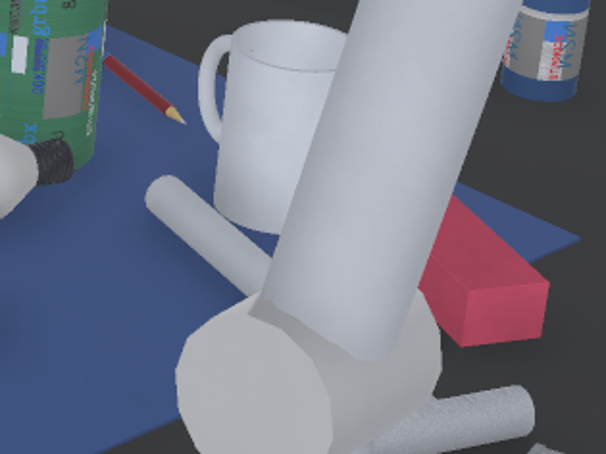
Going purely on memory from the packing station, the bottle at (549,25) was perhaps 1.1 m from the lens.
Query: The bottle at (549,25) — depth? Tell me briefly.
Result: Approximately 2.11 m.
